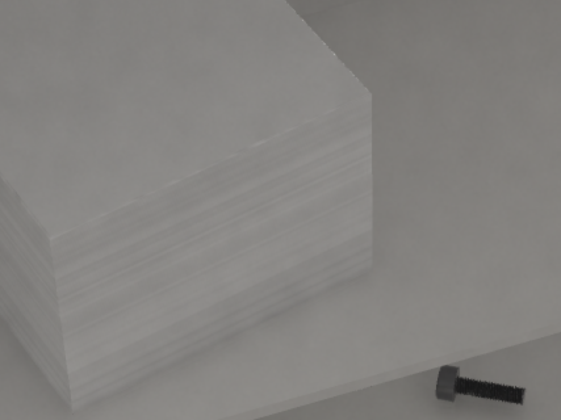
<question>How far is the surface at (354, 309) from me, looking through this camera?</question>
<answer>Estimated at 92.8 cm.</answer>
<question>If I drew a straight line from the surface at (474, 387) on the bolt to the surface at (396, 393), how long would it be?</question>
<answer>My estimate is 3.5 cm.</answer>
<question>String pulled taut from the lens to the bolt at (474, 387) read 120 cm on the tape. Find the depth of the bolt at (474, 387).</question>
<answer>That's given as 120 cm.</answer>
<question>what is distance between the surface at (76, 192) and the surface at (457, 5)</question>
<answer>23.4 cm</answer>
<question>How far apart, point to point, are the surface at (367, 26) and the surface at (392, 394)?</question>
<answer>I get 22.4 cm.</answer>
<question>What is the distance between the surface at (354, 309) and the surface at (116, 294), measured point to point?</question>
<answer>I get 9.6 cm.</answer>
